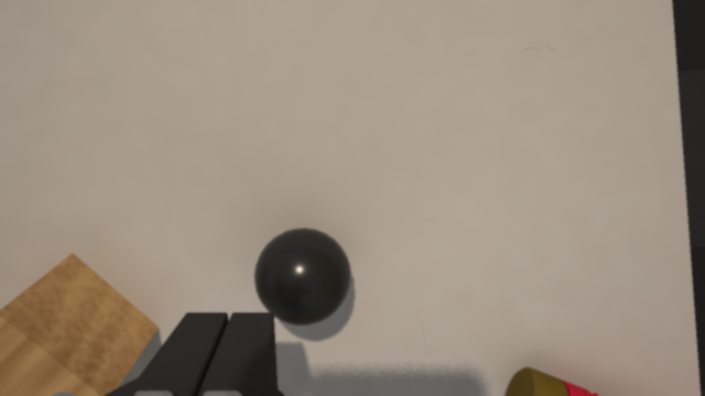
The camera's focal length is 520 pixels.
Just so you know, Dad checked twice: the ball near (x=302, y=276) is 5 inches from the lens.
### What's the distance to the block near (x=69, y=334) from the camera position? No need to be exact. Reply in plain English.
The distance between the lens and the block near (x=69, y=334) is 5 inches.

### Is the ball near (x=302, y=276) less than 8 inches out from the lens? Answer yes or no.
Yes

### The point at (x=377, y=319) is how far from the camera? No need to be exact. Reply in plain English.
Relative to the camera, the point at (x=377, y=319) sits at a depth of 6 inches.

